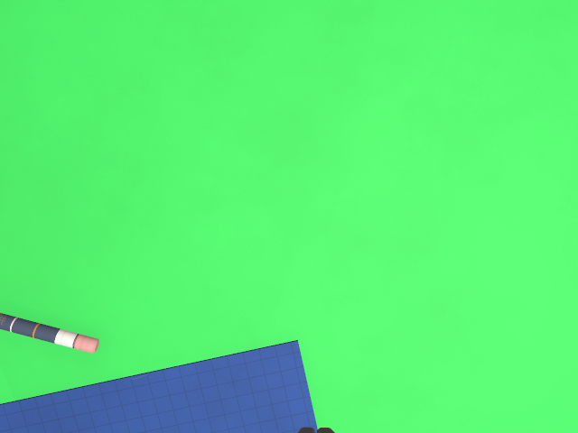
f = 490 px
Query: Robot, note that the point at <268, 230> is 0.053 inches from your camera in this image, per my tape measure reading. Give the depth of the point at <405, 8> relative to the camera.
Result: Around 10.1 inches.
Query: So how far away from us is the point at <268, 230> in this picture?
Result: That 0.053 inches doesn't fit this picture. I'd estimate 10.6 inches.
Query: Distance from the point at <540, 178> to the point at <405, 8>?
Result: ~4.6 inches
